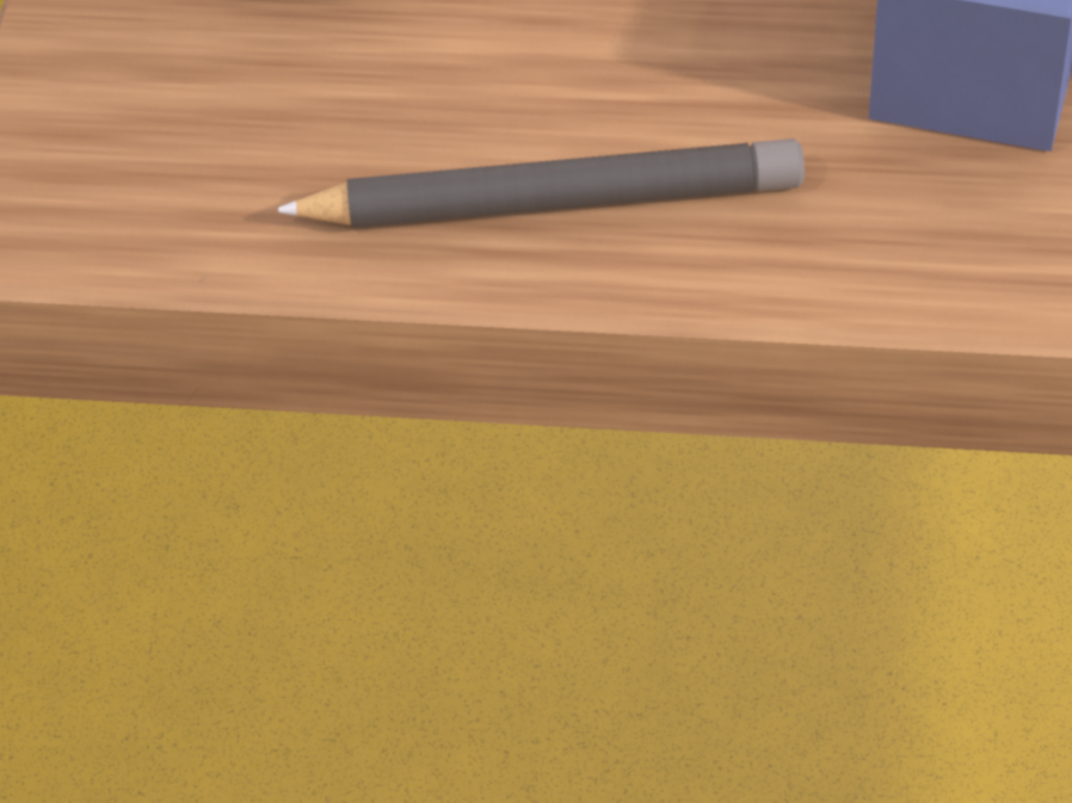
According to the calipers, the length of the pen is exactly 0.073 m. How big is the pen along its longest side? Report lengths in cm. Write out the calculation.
Actual span = 7.3 cm (given)
No estimate is needed, so the answer is 7.3 cm.
